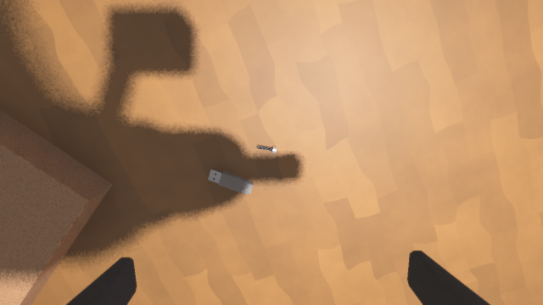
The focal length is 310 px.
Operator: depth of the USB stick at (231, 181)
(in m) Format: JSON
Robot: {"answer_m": 0.305}
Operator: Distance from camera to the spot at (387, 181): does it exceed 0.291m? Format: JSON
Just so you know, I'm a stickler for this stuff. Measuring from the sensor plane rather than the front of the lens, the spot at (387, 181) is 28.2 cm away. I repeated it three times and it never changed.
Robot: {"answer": false}
